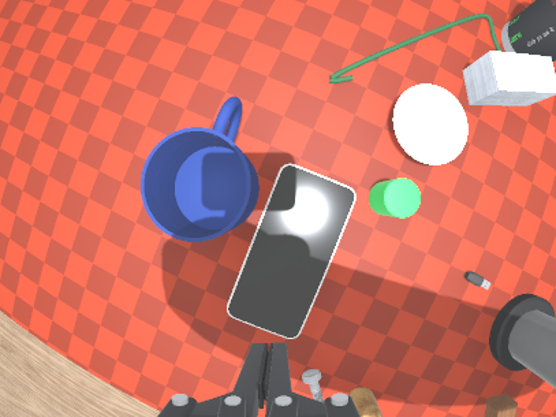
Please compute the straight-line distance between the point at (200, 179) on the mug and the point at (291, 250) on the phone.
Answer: Close to 4.3 inches.
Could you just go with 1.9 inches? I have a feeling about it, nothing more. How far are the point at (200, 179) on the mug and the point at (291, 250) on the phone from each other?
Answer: The distance is about 4.3 inches.
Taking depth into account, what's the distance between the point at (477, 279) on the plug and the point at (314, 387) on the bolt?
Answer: Approximately 7.8 inches.
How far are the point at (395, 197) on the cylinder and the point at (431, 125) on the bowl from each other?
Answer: Just about 4.2 inches.
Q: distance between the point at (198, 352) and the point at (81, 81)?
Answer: Around 12.6 inches.
